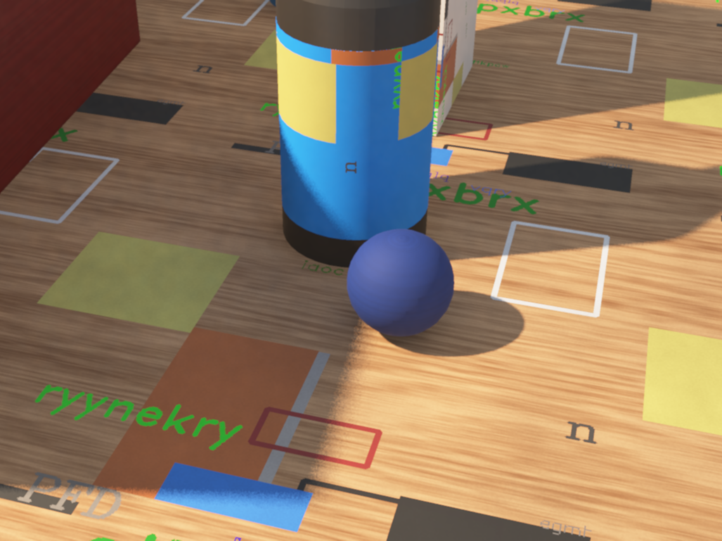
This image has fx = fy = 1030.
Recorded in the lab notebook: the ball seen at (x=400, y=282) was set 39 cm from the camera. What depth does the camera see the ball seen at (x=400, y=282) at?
39 cm, going by the figure you gave.

